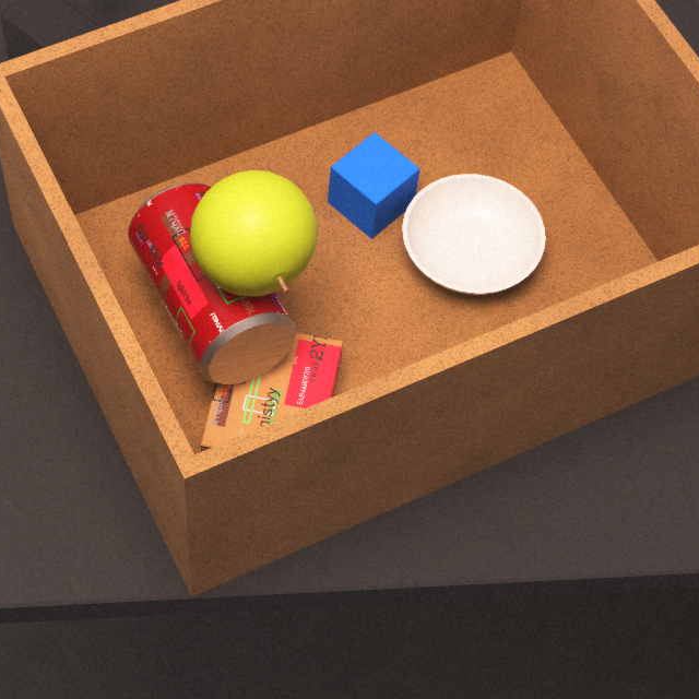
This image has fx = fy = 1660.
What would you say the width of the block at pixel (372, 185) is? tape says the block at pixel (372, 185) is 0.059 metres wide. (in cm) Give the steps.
Actual size ≈ 5.9 cm (as stated)
No estimate is needed, so the answer is 5.9 cm.
